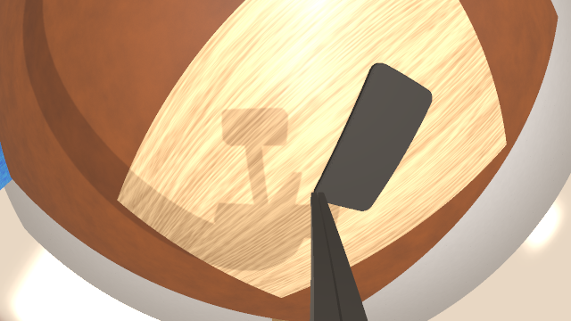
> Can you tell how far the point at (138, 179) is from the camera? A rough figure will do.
around 9 inches
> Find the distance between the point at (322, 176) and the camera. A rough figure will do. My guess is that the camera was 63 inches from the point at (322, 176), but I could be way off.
around 8 inches
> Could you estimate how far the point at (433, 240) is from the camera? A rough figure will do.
around 11 inches
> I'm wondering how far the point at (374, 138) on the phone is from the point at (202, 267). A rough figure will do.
around 13 inches
